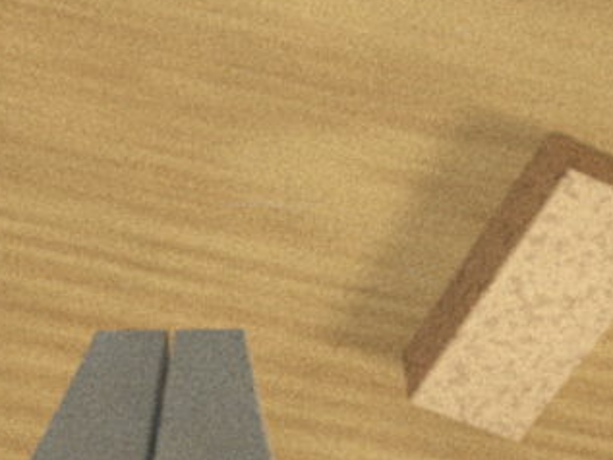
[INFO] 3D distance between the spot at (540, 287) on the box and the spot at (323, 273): 0.066 metres
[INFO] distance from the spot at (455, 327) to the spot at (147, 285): 0.097 metres
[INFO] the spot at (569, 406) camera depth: 0.323 metres
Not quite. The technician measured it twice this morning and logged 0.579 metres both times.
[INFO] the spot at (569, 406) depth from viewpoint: 0.579 metres
